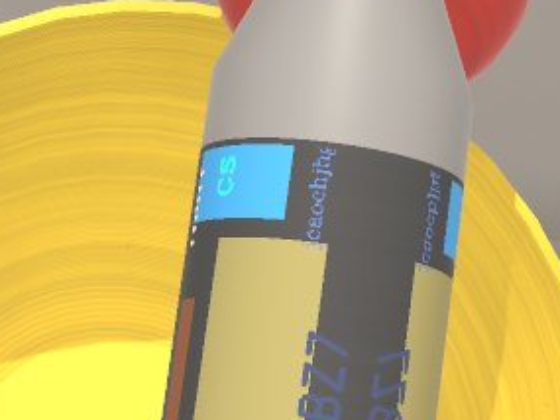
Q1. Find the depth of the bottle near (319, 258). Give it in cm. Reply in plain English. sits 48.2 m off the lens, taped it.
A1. That 48.2 m doesn't fit this picture. I'd estimate 48.2 cm.

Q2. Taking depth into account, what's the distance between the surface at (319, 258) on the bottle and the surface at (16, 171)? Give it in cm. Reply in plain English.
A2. My estimate is 15.5 cm.

